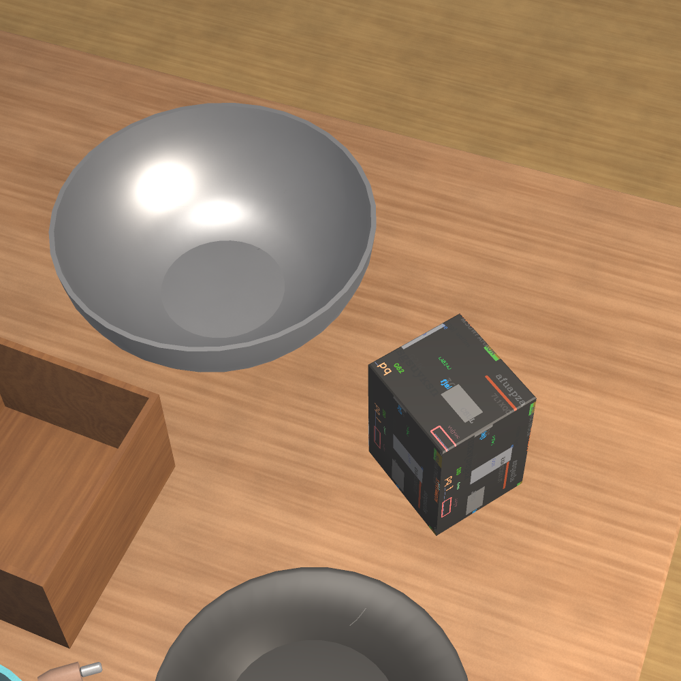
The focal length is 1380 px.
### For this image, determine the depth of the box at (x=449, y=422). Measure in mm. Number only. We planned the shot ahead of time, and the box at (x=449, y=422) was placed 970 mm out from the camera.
970

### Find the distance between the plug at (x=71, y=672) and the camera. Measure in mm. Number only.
979

